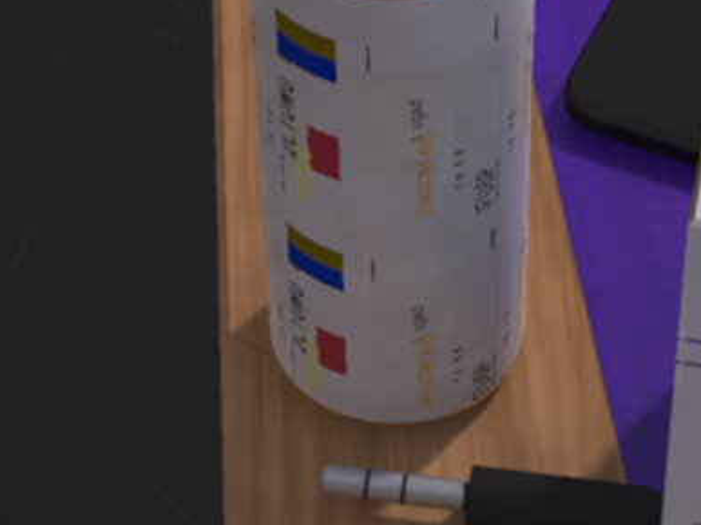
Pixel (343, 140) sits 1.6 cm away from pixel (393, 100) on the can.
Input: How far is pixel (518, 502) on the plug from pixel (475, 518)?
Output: Around 1 cm.
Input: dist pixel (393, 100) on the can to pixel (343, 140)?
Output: 1.6 cm.
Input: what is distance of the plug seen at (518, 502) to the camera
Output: Around 66.8 cm.
